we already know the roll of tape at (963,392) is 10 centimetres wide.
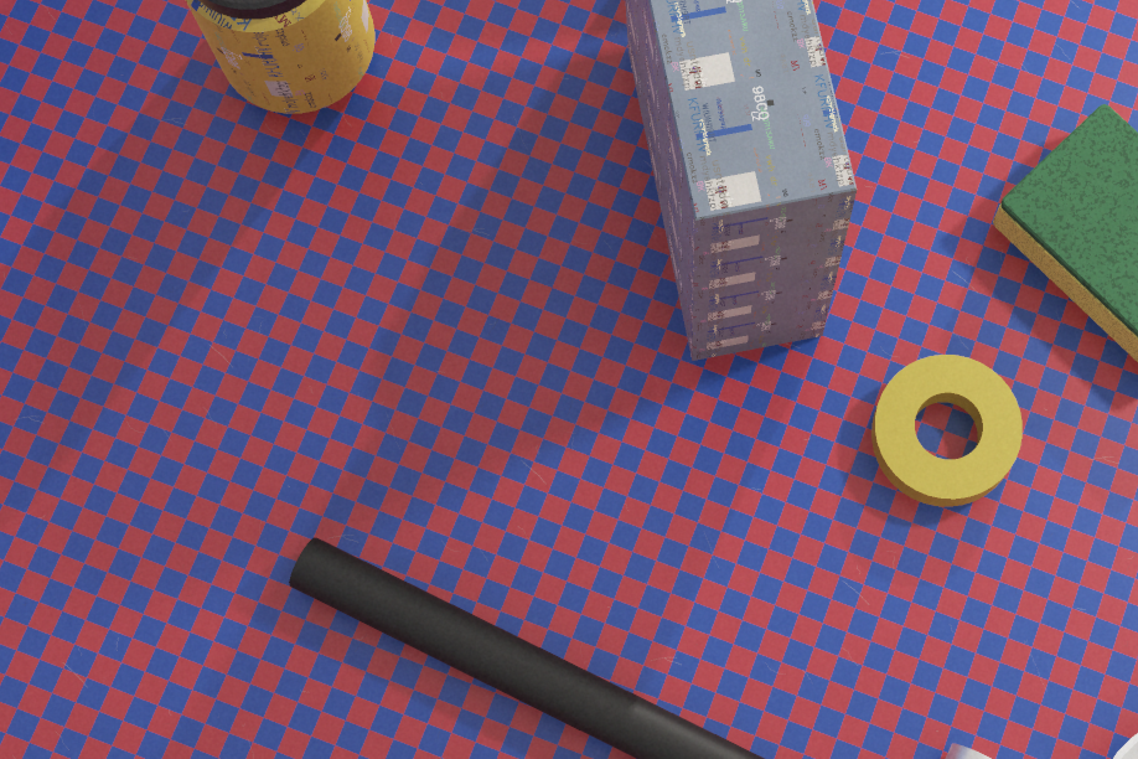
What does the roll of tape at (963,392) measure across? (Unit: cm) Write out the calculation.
Physical size = 10.0 cm (from the question)
So the width is 10.0 cm.
